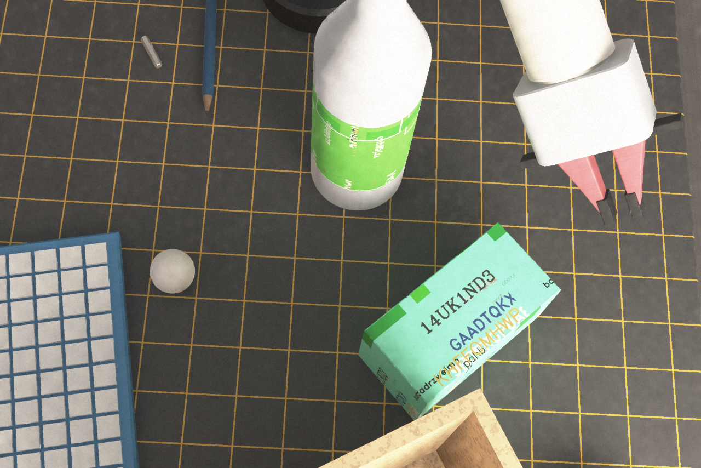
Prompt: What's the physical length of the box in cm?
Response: roughly 14.3 centimeters

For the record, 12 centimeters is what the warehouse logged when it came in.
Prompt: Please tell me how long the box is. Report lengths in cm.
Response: 12 centimeters

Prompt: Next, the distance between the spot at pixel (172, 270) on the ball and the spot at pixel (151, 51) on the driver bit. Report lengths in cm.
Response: roughly 17.3 centimeters

